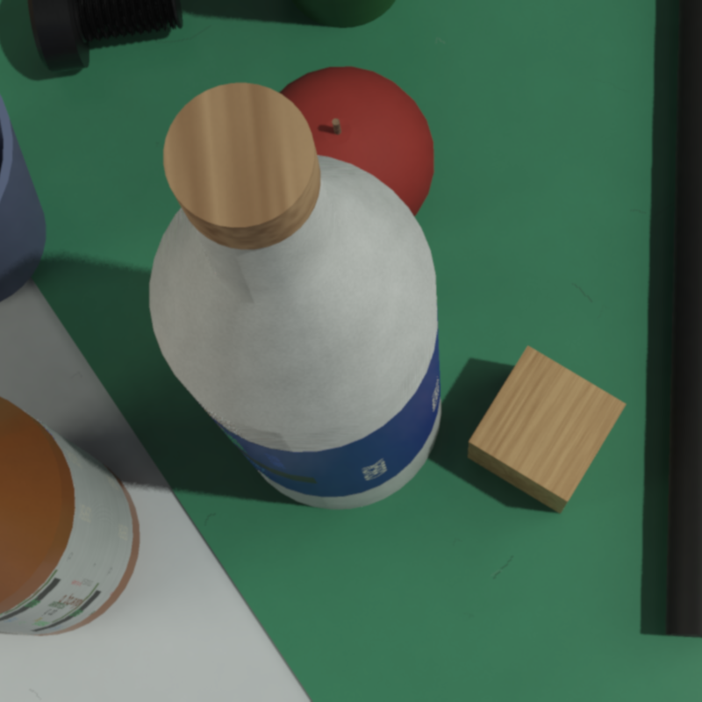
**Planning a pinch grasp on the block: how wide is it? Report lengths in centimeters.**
3.9 cm

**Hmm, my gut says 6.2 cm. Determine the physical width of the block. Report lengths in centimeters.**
3.9 cm

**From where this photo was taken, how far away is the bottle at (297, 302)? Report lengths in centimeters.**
39.6 cm

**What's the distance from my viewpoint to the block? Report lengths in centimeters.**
58.9 cm

